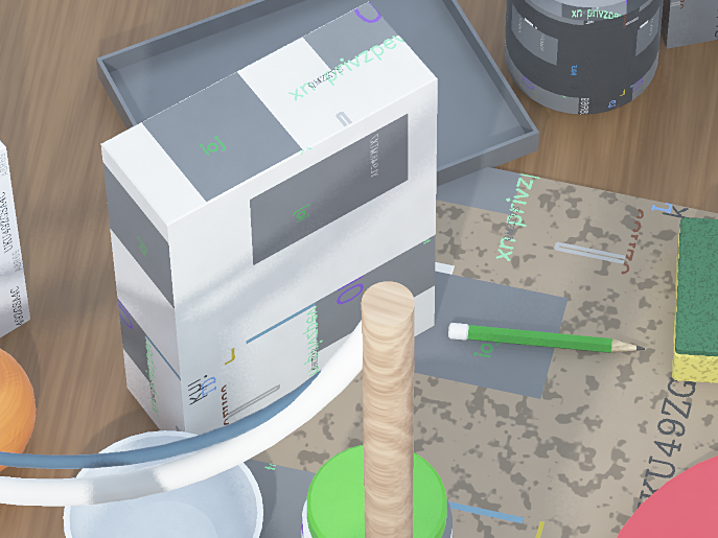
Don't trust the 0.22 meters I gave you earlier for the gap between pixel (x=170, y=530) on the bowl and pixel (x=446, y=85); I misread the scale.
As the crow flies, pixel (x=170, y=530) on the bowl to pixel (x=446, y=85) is 0.32 meters.
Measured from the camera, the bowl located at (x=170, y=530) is 1.91 meters away.
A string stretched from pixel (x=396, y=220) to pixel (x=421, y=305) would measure 0.09 meters.
